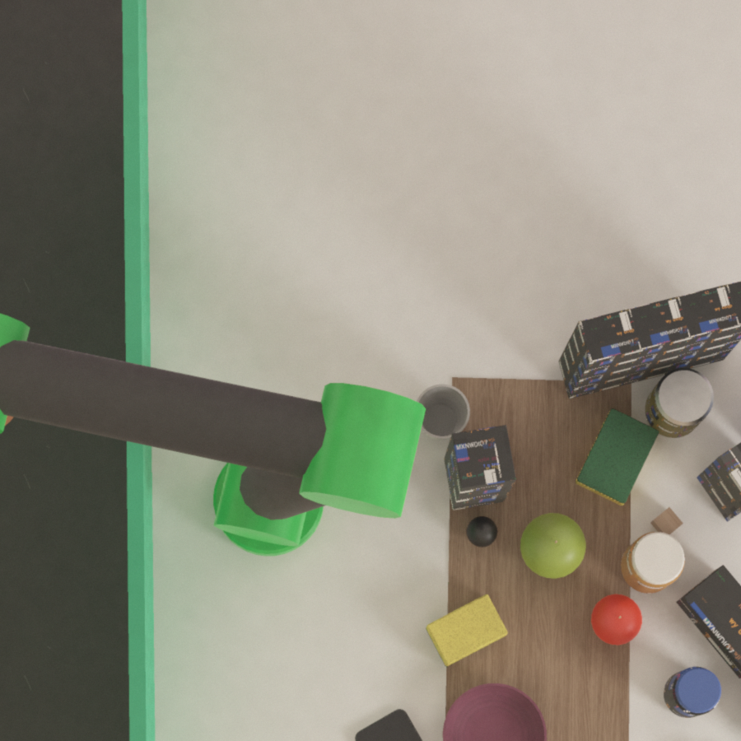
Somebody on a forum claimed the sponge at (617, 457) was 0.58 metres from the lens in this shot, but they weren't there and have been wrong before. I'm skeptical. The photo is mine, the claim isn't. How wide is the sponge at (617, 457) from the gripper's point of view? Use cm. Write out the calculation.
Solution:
Distance ≈ 318.9 cm
Edges: (593, 445), (640, 468)
Apparent size = sqrt((640 - 593)^2 + (468 - 445)^2) = 52 px
Focal length ≈ 2480 px
Physical size = distance * apparent size / focal length = 318.9 * 52 / 2480 = 6.7 cm
